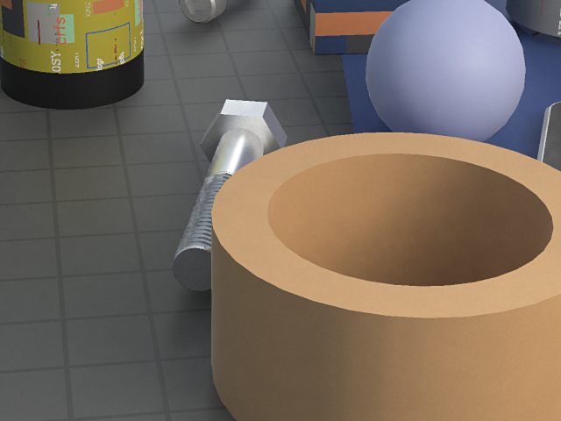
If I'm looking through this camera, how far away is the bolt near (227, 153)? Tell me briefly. Estimated at 50.8 cm.
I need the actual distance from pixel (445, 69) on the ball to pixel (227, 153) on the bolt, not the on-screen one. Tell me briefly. Around 8 cm, point to point.
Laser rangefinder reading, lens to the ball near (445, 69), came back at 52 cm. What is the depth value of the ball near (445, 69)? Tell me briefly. The depth is 52 cm.
